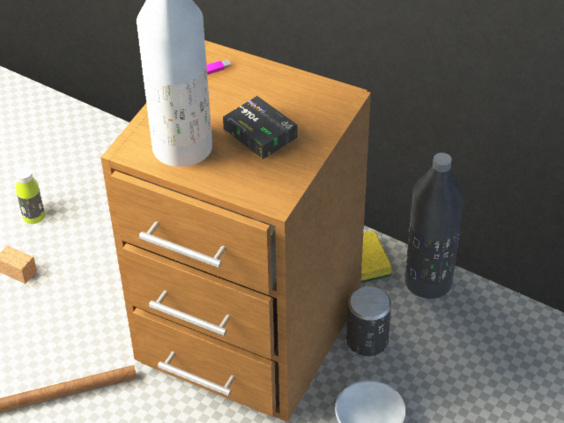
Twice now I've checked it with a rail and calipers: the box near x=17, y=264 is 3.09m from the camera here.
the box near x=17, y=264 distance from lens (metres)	3.09
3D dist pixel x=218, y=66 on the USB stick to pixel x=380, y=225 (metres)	1.37
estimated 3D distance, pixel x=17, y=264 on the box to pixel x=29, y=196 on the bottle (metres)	0.2
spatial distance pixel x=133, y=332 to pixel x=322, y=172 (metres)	0.7
